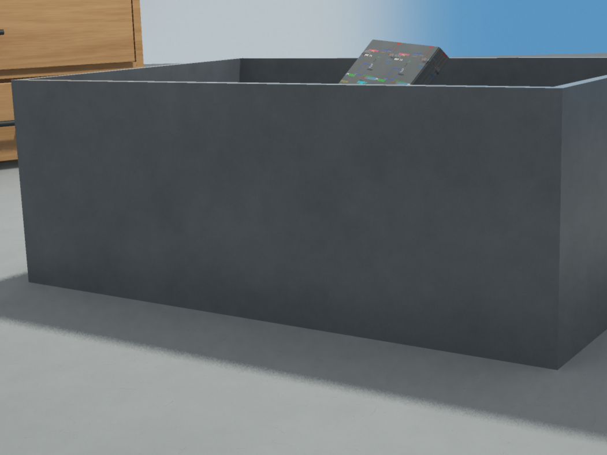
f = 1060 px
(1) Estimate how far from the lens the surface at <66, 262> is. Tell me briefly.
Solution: Roughly 112.2 cm.
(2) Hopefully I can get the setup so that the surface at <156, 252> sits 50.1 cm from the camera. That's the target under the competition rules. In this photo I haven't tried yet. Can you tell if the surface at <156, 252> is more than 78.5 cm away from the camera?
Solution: yes
